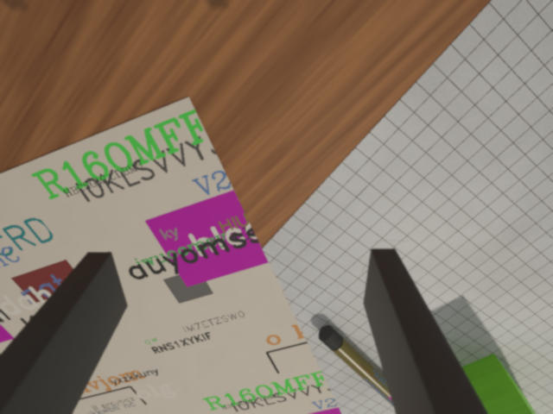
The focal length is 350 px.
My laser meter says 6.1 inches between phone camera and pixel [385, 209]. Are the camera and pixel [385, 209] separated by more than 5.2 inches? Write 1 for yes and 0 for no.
1
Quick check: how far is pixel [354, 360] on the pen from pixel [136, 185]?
5.6 inches.
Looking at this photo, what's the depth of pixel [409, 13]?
4.7 inches.
